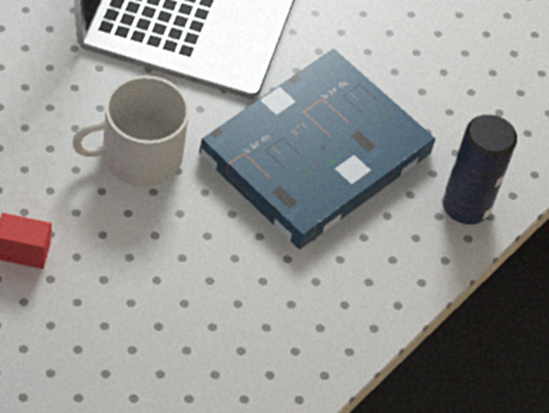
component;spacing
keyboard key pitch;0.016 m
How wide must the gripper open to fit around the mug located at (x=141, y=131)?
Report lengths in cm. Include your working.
Depth ≈ 207.9 cm
Opposite edges: (106, 107), (183, 154)
Size in pixels = sqrt((183 - 106)^2 + (154 - 107)^2) = 90 px
Focal length ≈ 1950 px
Real size = depth * size in pixels / focal length = 207.9 * 90 / 1950 = 9.6 cm
